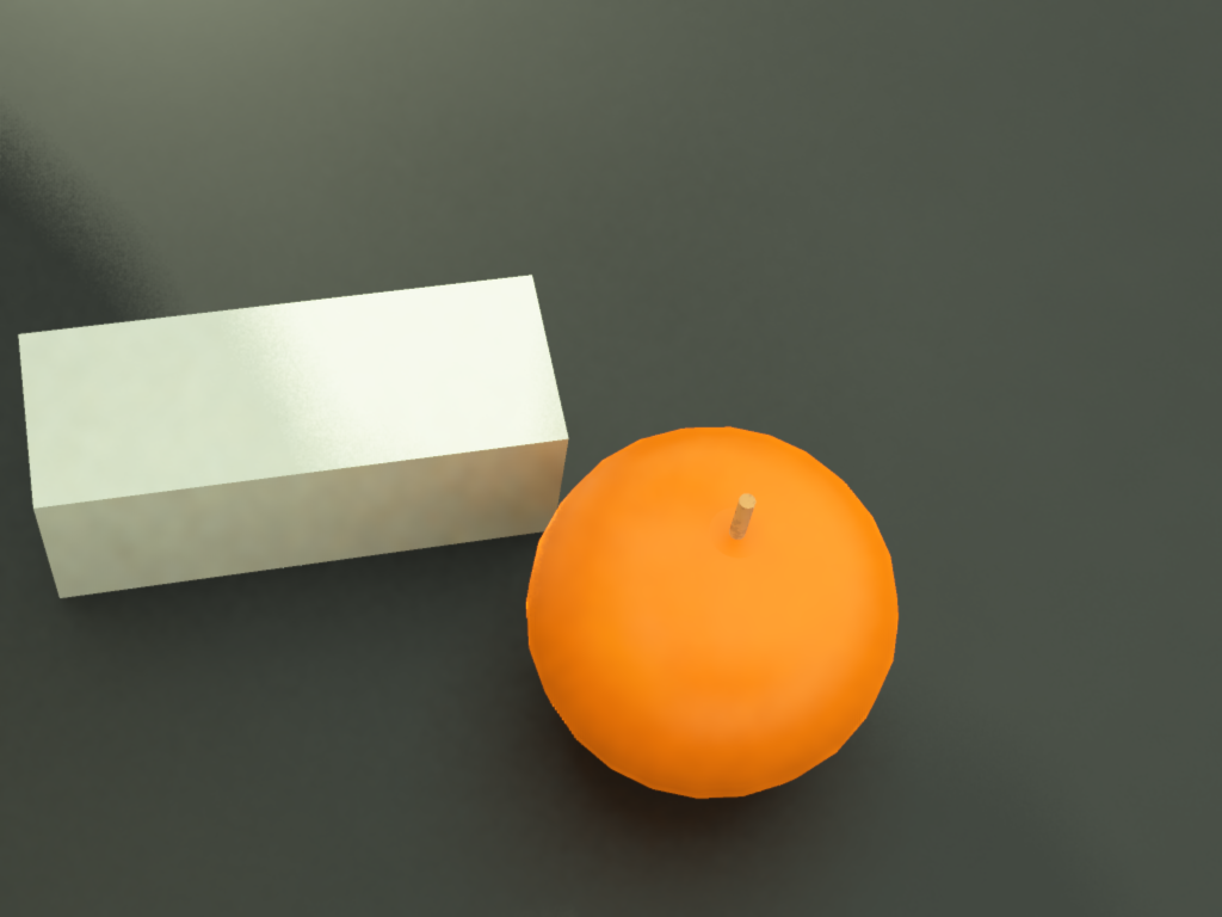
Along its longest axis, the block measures 86mm.
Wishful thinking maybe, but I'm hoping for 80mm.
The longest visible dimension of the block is 86mm.
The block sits 348mm from the camera.
